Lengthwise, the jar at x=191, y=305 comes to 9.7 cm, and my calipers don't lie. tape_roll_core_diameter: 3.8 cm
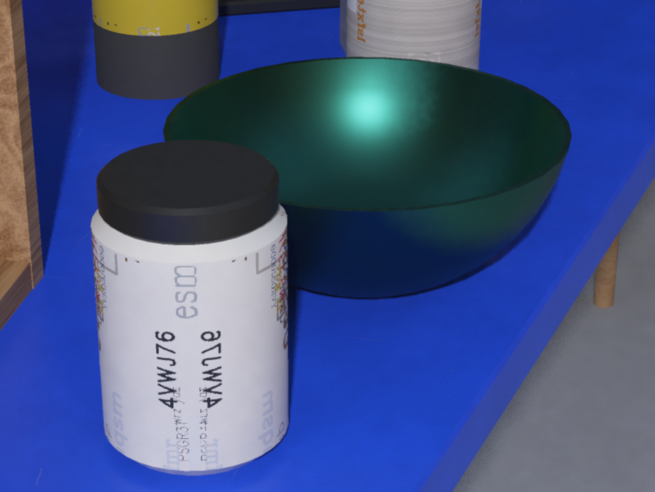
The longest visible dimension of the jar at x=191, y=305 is 9.7 cm.
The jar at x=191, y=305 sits 50 cm from the camera.
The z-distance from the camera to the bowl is 69.3 cm.
